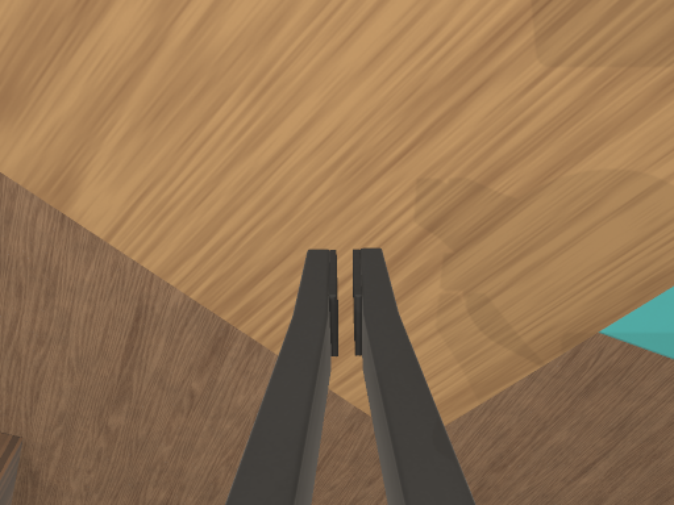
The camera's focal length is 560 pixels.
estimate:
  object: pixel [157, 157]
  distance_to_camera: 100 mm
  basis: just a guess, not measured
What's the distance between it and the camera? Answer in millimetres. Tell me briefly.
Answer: That's 203 mm.
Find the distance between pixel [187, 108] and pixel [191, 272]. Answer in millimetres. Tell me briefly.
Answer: Just about 71 mm.
